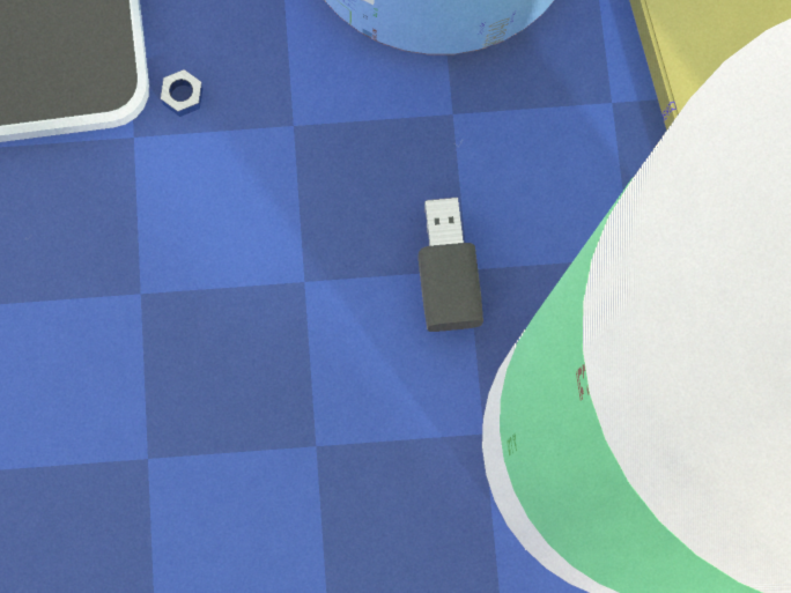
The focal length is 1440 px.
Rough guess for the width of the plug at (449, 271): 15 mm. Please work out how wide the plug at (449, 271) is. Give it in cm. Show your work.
Depth ~ 34.9 cm
Edge pixels: (419, 267), (475, 261)
Span in pixels = sqrt((475 - 419)**2 + (267 - 261)**2) = 56 px
Physical span = depth * span in pixels / focal length = 34.9 * 56 / 1440 = 1.4 cm
